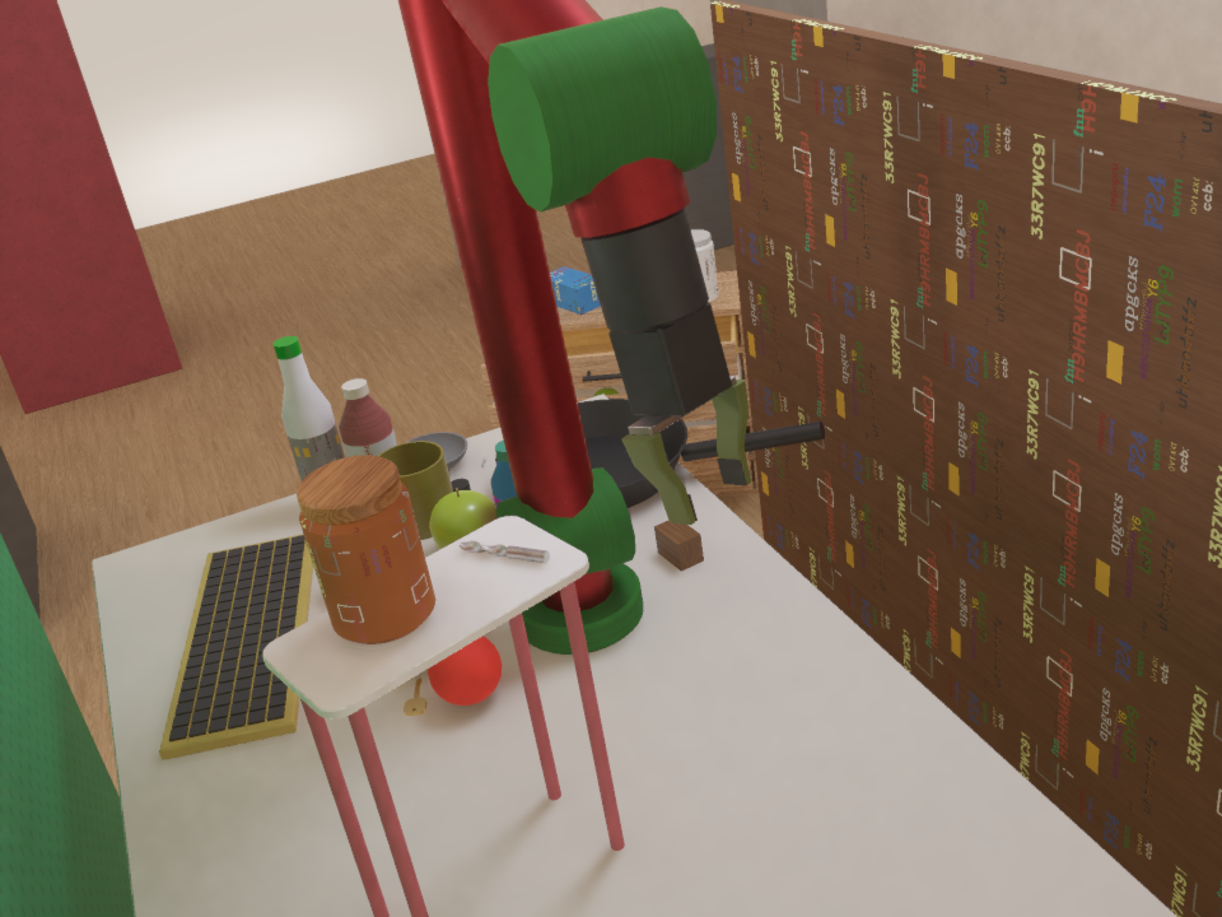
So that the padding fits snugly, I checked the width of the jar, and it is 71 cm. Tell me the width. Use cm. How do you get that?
71 cm can't be right, so I'll go by the picture.
Depth ≈ 83.2 cm
Edges: (313, 563), (419, 536)
Apparent span = √((419 − 313)² + (563 − 536)²) = 109 px
Focal length ≈ 1260 px
True span = depth × apparent span ÷ focal length = 83.2 × 109 ÷ 1260 = 7.2 cm
